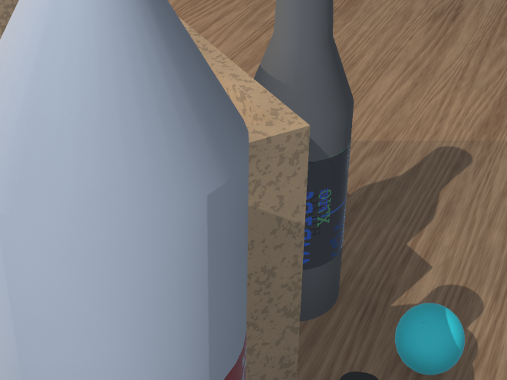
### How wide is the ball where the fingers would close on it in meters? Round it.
~0.04 m.

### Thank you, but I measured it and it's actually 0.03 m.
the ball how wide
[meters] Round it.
0.03 m.

